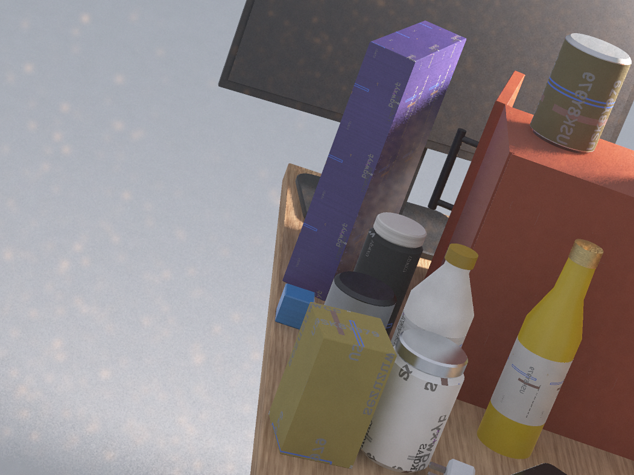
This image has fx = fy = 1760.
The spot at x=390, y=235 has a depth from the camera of 1.84 m.
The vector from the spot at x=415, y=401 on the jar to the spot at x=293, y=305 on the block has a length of 0.28 m.
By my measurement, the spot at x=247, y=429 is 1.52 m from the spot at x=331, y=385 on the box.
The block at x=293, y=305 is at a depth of 1.89 m.
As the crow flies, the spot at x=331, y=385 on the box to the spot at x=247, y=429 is 1.52 m.
